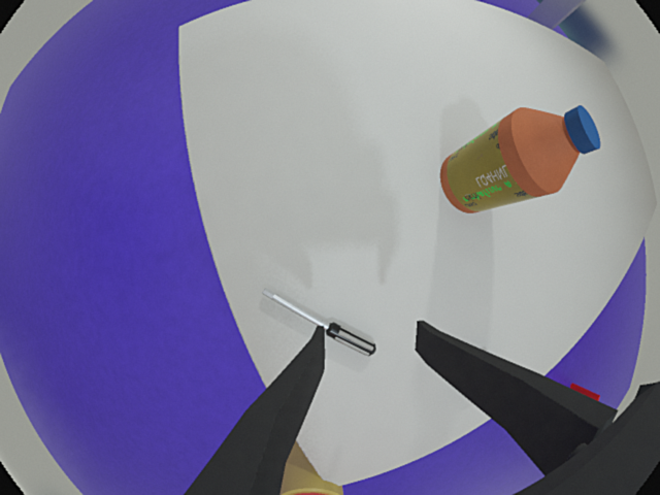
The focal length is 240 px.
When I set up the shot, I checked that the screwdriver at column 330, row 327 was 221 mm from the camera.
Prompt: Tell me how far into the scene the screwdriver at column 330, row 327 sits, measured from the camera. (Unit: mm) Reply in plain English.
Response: In camera coordinates, the screwdriver at column 330, row 327 has a depth of 221 mm.

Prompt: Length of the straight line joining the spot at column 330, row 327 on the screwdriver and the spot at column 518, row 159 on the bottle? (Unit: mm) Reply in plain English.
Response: The Euclidean distance from the spot at column 330, row 327 on the screwdriver to the spot at column 518, row 159 on the bottle measures 213 mm.

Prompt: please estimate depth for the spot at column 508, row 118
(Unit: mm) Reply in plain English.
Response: The spot at column 508, row 118 sits 134 mm from the camera.

